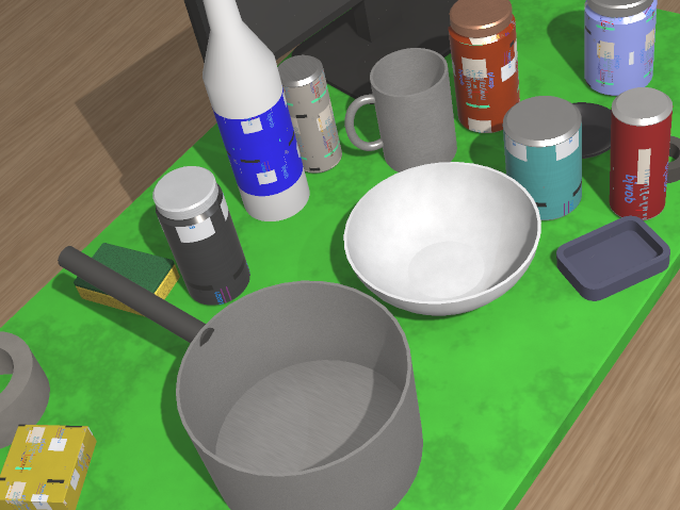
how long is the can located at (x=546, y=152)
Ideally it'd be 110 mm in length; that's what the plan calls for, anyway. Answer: The overall length of the can located at (x=546, y=152) works out to 125 mm.
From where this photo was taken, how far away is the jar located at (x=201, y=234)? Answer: The jar located at (x=201, y=234) has a depth from the camera of 1024 mm.
